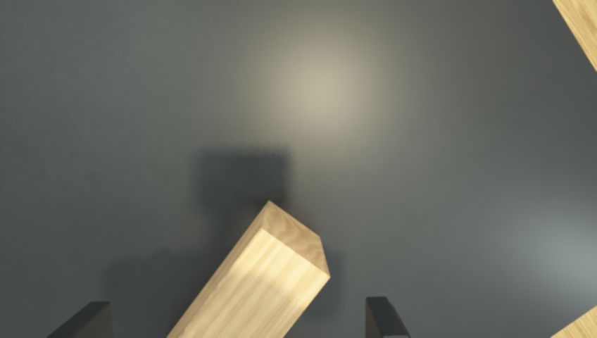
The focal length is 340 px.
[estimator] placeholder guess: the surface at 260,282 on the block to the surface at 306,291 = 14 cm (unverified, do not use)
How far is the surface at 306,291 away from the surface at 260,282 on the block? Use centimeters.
2.2
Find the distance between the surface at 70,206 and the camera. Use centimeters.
21.5
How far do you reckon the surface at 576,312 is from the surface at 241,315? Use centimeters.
23.1
